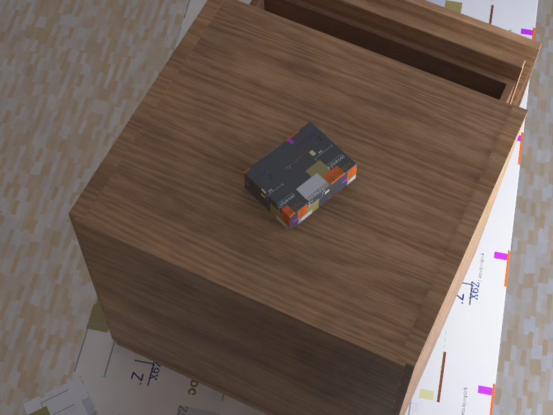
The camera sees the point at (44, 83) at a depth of 2301mm.
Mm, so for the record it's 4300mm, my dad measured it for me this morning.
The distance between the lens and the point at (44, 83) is 4300mm.
